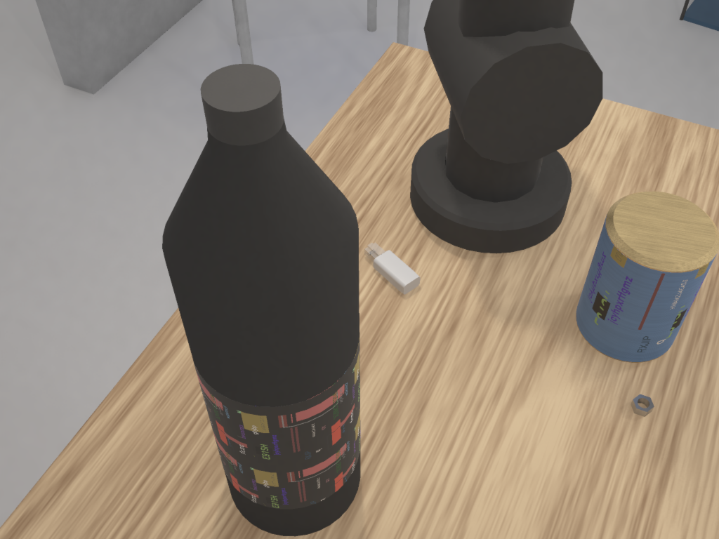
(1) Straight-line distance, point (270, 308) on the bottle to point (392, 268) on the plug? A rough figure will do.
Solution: 31 cm
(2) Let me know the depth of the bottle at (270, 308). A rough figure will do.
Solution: 33 cm
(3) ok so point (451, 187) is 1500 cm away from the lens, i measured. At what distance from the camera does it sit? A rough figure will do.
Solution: About 67 cm, going by the photo. Is 1500 cm a typo?
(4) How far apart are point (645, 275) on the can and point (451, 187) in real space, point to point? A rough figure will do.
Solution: 20 cm
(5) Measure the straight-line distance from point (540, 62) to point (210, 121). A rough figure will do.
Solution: 30 cm
